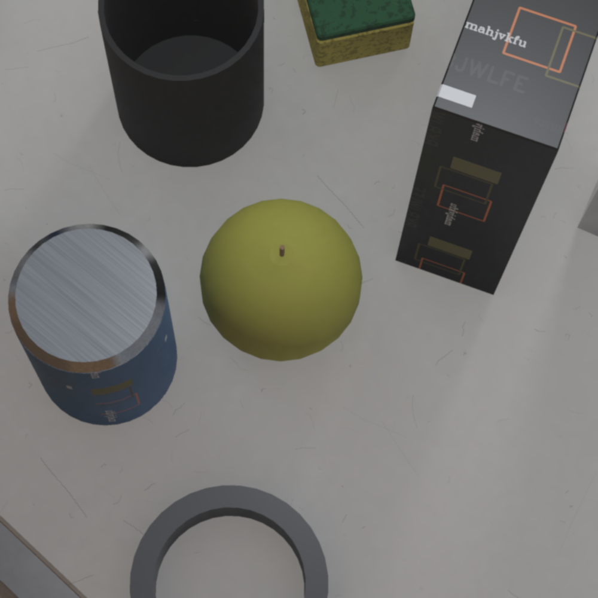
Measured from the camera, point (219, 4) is 83.5 centimetres away.
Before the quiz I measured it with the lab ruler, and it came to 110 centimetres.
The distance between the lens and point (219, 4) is 110 centimetres.
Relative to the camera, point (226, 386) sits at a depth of 107.4 centimetres.
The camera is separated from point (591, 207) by 107.8 centimetres.
